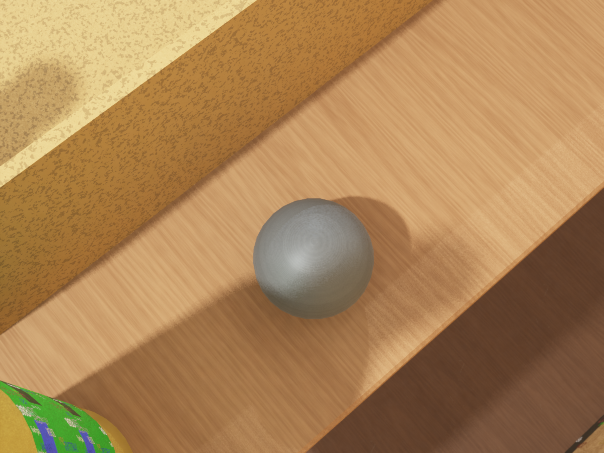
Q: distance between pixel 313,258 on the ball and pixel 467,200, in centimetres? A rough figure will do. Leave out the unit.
11

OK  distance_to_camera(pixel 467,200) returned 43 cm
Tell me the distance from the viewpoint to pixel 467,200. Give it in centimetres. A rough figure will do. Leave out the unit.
43

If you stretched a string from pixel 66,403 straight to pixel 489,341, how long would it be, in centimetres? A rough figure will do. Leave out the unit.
80

